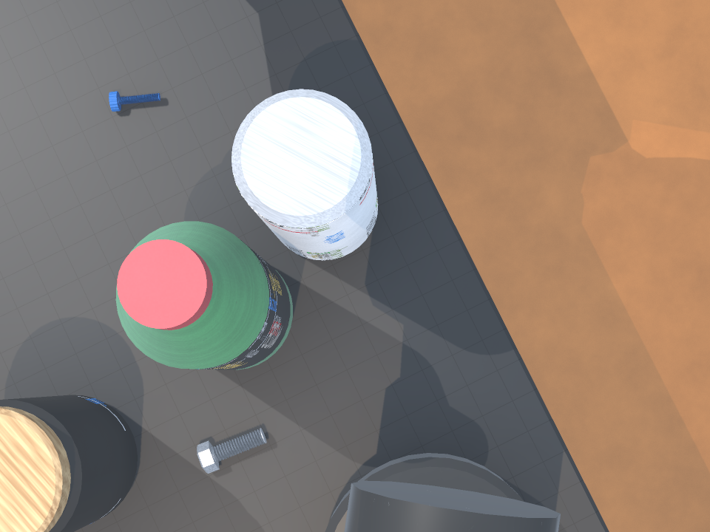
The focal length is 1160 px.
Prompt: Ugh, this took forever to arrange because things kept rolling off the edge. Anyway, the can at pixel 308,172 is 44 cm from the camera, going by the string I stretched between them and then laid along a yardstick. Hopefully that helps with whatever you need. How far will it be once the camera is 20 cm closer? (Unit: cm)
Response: 24 cm

